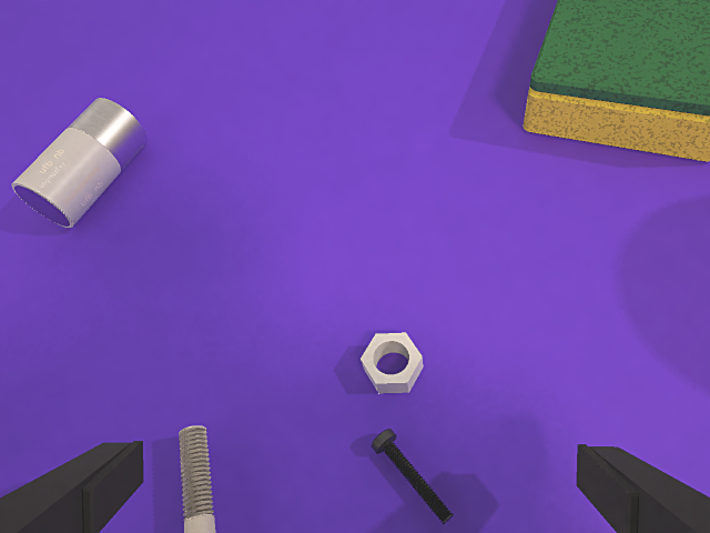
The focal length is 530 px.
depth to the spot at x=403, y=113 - 23 centimetres.
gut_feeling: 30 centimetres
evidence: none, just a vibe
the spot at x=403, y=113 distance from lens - 23 centimetres.
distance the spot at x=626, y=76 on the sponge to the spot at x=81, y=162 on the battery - 20 centimetres.
